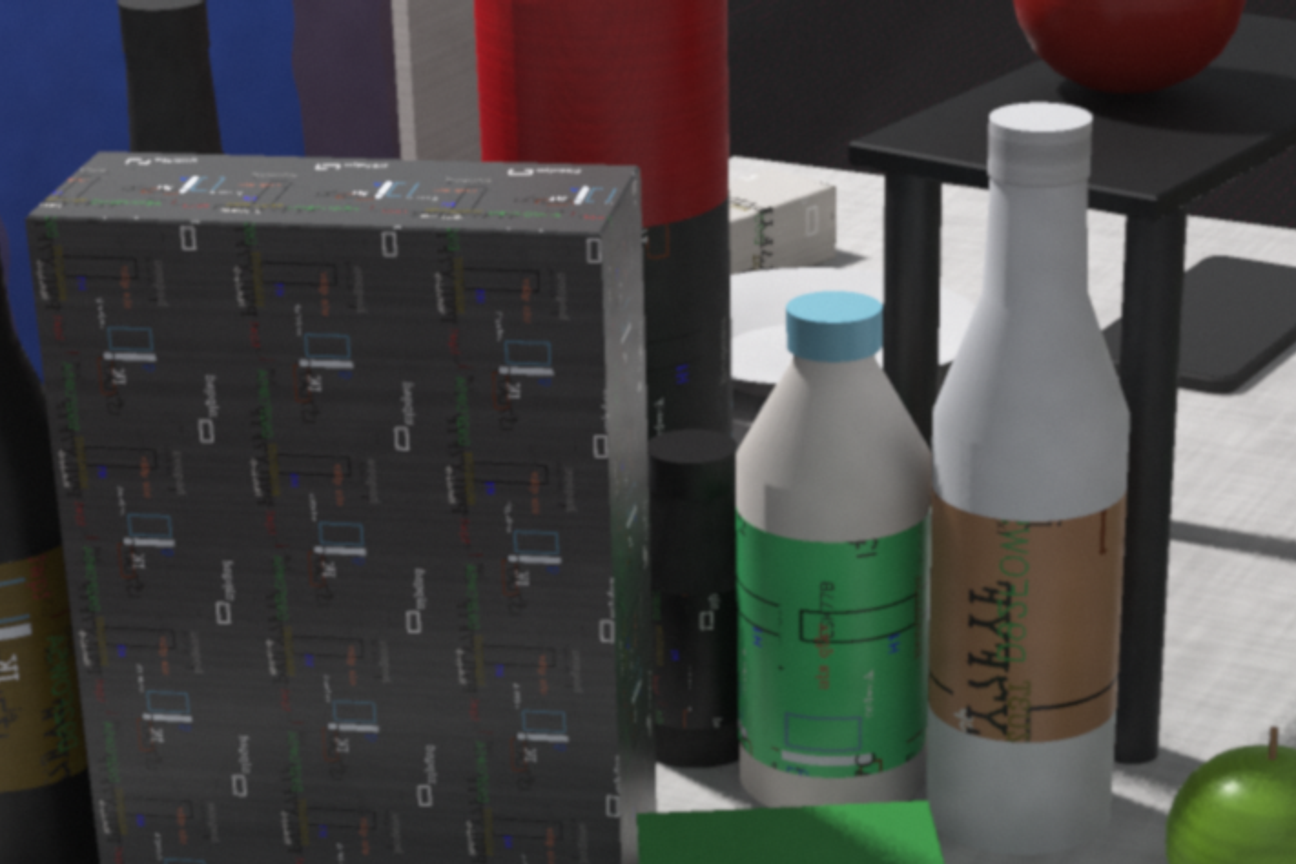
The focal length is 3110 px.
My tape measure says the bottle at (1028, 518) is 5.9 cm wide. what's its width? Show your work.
True size = 5.9 cm (from the question)
No estimate is needed, so the answer is 5.9 cm.
